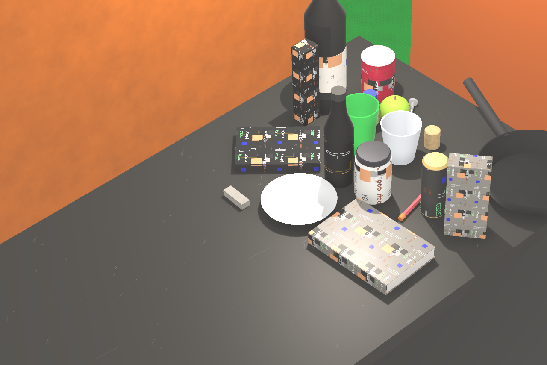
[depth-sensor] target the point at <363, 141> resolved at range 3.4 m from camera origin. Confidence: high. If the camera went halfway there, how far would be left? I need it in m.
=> 1.7 m
